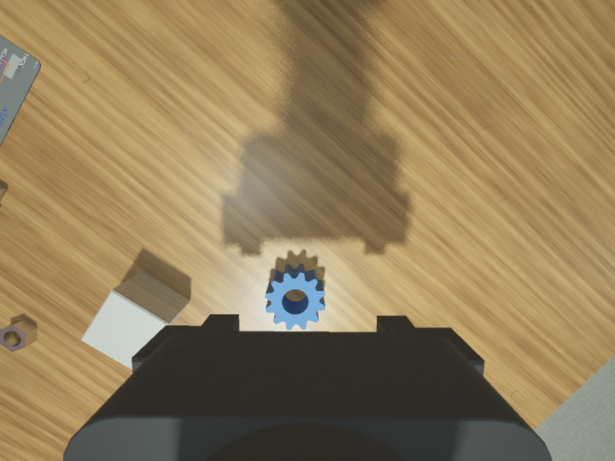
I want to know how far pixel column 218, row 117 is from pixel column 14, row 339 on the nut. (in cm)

19.3 centimetres

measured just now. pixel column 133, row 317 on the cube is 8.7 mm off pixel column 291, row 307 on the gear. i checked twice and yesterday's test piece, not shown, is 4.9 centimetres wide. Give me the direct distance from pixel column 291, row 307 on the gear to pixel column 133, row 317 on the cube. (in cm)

8.7 mm can't be right. It looks like about 8.7 centimetres.

